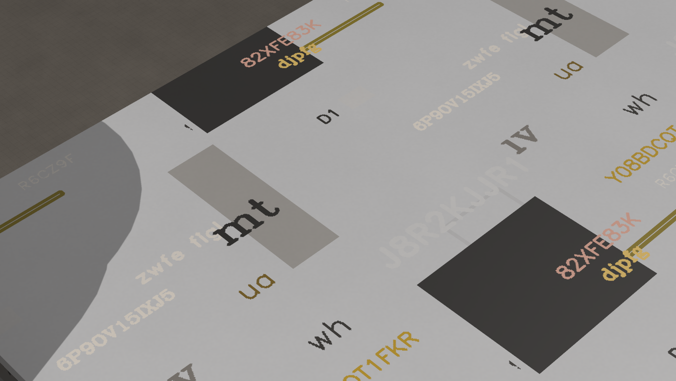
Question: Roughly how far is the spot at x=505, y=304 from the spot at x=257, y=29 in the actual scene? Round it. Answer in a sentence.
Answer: From the spot at x=505, y=304 to the spot at x=257, y=29 it is 60 in.

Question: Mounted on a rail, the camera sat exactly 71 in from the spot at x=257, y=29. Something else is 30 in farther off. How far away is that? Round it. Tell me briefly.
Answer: That would be 101 in.

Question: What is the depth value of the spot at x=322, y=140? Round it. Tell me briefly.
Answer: The camera depth at the spot at x=322, y=140 is 12 in.

